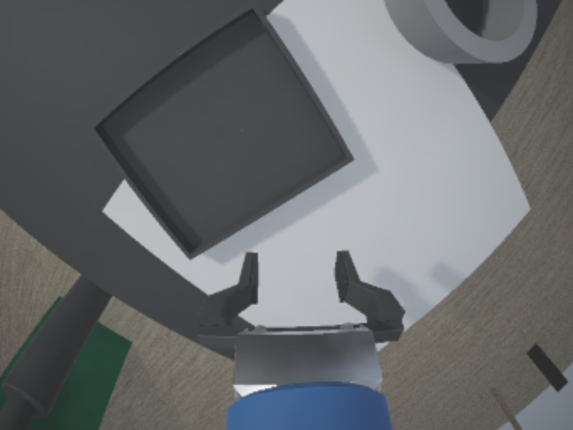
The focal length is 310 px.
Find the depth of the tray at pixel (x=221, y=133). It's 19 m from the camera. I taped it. About 19 centimetres, going by the photo. Is 19 m a typo?
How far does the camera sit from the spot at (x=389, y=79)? I'd say 18.7 centimetres.
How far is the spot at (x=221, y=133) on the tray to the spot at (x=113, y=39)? Estimated: 10.3 centimetres.
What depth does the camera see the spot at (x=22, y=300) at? Approximately 125.3 centimetres.
